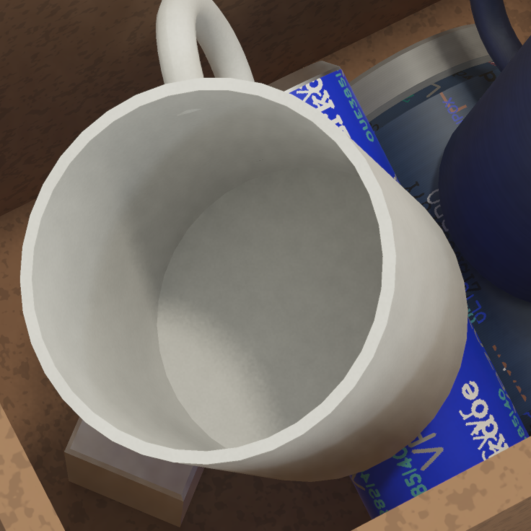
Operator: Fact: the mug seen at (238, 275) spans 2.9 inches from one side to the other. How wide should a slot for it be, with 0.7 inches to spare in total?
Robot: It works out to 3.6 inches.
